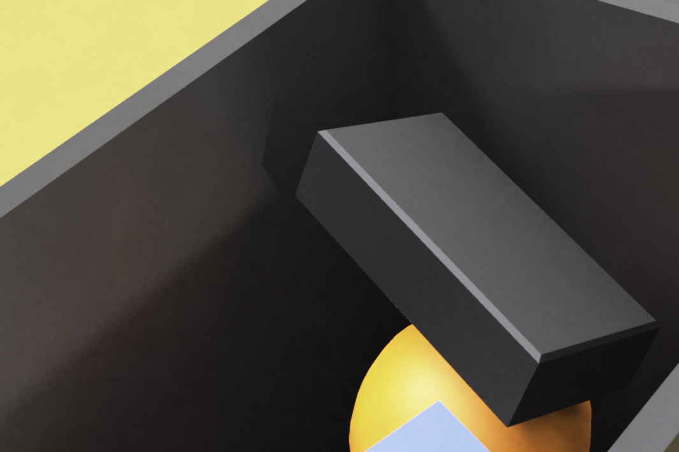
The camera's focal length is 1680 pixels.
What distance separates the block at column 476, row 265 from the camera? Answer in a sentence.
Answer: That's 47 cm.
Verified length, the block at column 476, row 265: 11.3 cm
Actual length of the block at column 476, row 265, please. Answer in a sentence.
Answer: It's 11.3 cm long.
